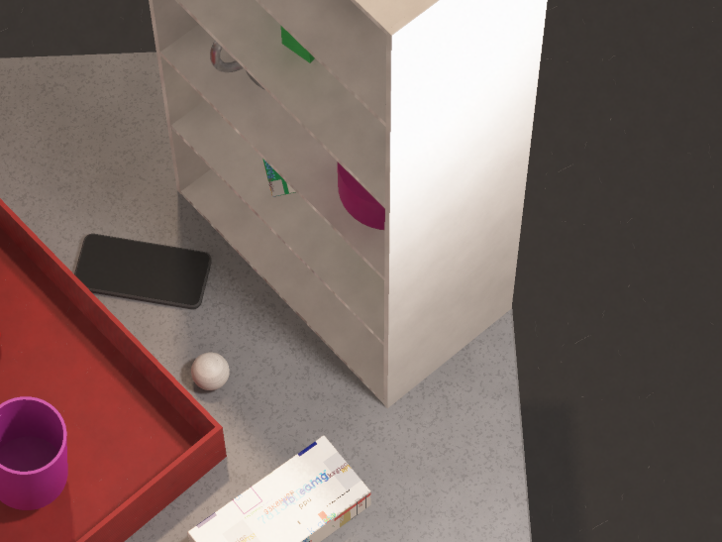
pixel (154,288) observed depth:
2.51 m.
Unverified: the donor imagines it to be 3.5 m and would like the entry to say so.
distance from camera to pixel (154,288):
2.51 m.
